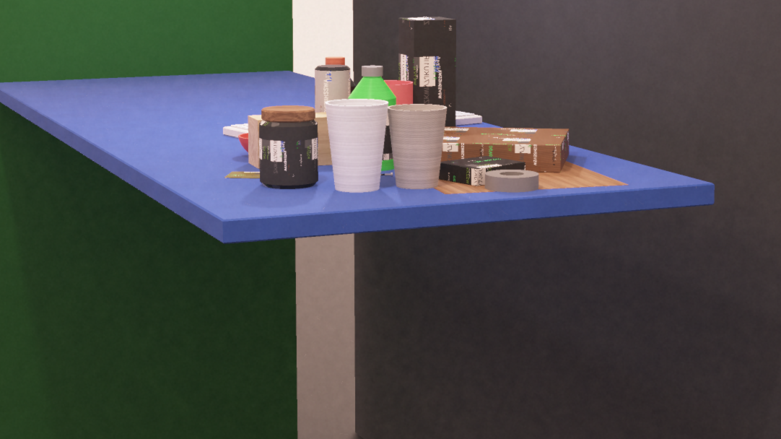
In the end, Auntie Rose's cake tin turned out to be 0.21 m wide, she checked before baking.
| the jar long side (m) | 0.11 |
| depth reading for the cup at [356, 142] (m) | 2.14 |
